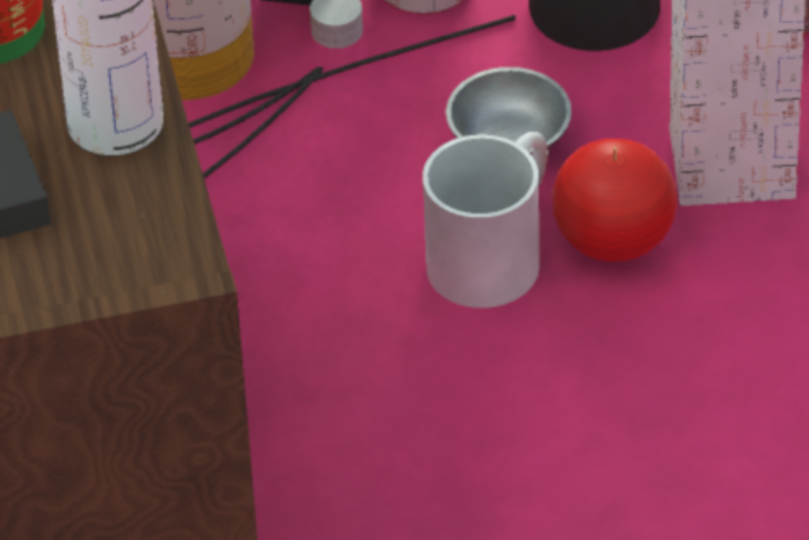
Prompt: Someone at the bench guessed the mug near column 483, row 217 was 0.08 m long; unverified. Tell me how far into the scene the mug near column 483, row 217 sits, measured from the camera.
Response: 2.67 m

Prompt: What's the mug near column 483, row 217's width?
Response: 0.07 m

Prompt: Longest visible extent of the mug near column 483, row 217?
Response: 0.11 m

